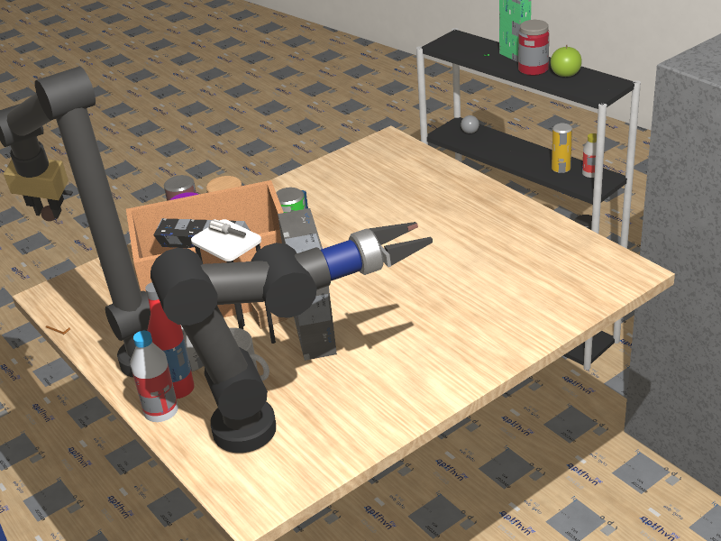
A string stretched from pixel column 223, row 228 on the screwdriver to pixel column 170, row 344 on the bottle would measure 0.23 m.
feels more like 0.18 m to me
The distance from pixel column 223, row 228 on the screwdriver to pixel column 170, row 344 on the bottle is 0.23 m.
